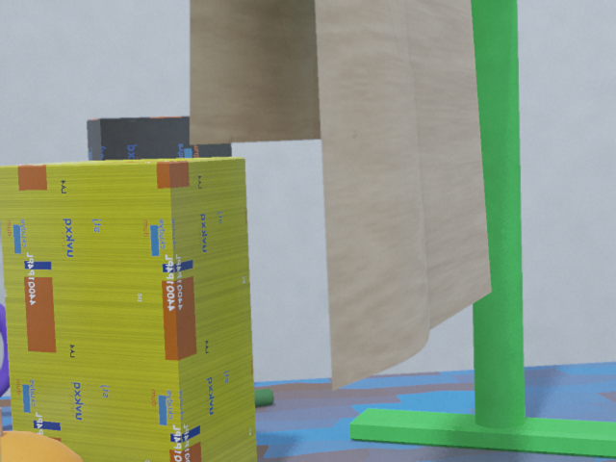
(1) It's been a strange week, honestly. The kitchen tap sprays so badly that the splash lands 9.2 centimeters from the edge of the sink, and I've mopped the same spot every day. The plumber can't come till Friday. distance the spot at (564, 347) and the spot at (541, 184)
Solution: 43.9 centimeters.
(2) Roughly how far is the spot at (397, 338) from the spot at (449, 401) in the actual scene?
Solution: 38.4 centimeters.
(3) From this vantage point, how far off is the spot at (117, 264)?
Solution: 45.5 centimeters.
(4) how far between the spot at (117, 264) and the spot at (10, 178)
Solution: 6.5 centimeters.
